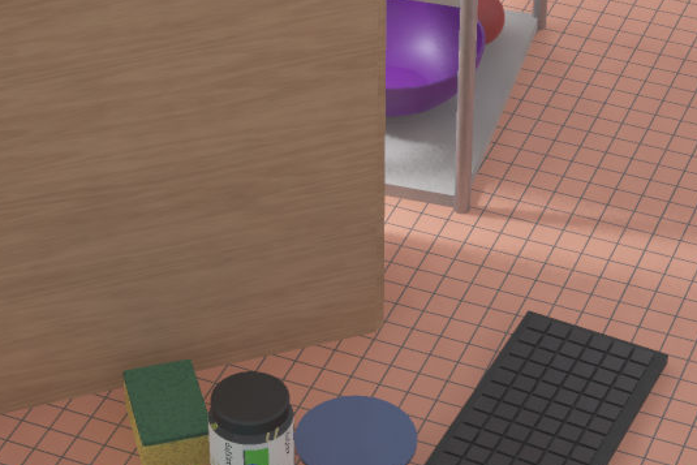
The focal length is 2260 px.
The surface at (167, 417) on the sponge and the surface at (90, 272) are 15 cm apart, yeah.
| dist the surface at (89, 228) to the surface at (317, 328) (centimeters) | 28 |
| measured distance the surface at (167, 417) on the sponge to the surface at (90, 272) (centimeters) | 15 |
